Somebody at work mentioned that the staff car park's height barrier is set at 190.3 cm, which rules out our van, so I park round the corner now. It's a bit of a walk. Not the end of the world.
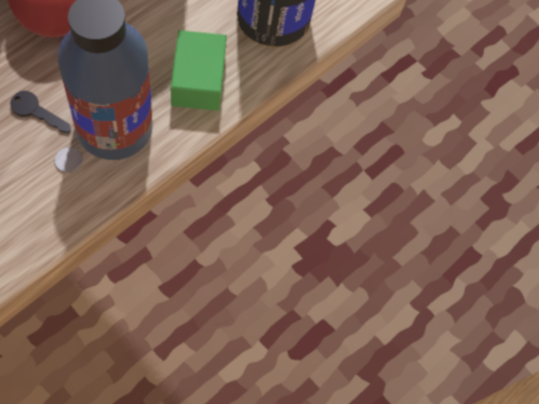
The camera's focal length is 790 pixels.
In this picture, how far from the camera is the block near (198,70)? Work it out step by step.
Actual span ≈ 5.0 cm
Edges: (194, 107), (201, 33)
Span in the image = √((201 − 194)² + (107 − 33)²) = 74 px
Distance = focal length × actual span ÷ span in the image = 790 × 5.0 ÷ 74 = 53.4 cm
